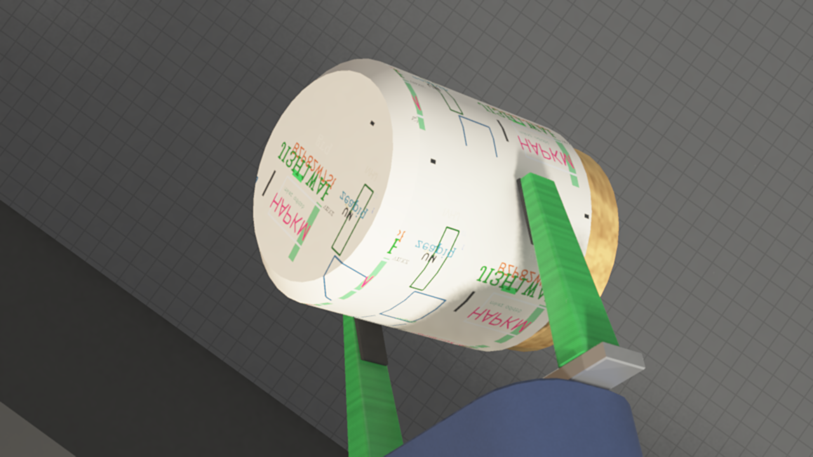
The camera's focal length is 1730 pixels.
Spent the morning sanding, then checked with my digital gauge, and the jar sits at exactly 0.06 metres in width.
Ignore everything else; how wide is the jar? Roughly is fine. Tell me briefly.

0.06 metres wide.

